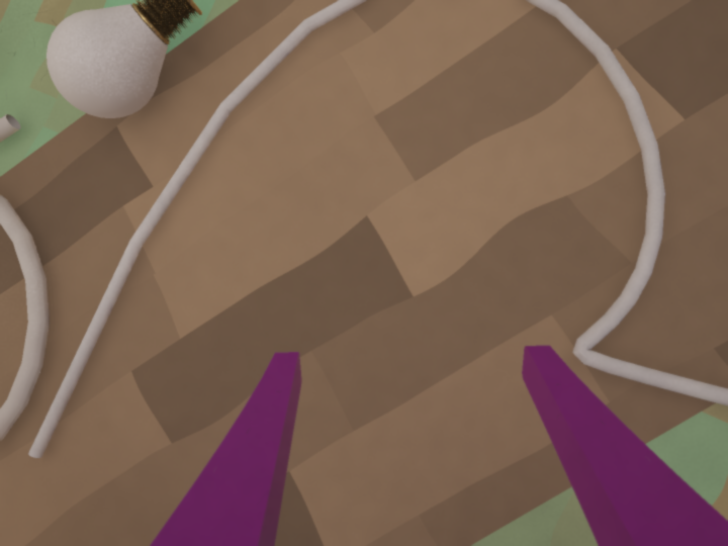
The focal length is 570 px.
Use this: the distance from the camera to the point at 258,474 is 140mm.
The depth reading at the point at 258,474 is 140mm.
